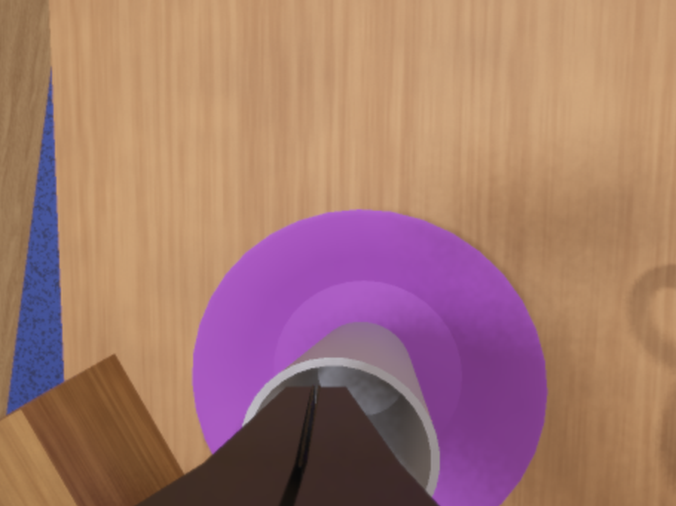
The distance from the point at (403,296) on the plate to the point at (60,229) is 191mm.
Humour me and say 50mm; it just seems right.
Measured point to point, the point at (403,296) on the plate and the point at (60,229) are 191mm apart.
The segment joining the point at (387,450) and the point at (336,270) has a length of 189mm.
